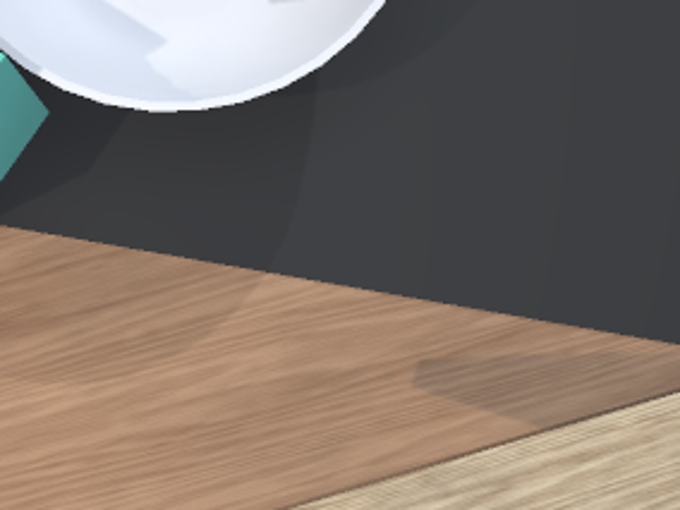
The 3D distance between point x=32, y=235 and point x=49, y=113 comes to 4.6 cm.
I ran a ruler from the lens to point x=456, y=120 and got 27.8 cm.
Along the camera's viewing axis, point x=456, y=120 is 27.8 cm out.
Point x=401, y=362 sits 26.4 cm from the camera.
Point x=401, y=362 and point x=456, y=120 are 9.2 cm apart.
